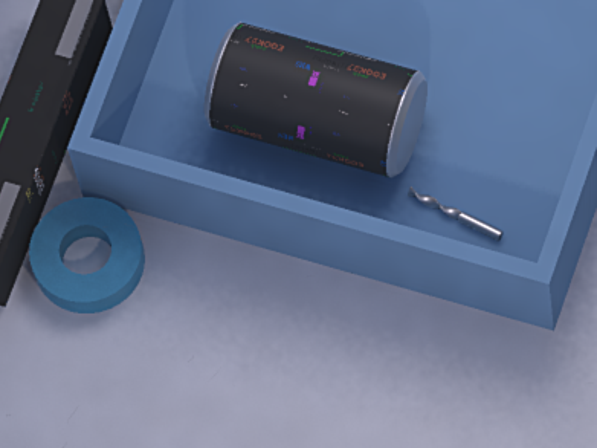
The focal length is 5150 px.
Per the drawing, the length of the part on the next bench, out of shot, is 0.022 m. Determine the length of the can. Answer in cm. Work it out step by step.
Distance from the camera: about 308.3 cm
Edges: (211, 71), (419, 128)
Size in pixels = sqrt((419 - 211)^2 + (128 - 71)^2) = 216 px
Actual size = distance from the camera * size in pixels / focal length = 308.3 * 216 / 5150 = 12.9 cm
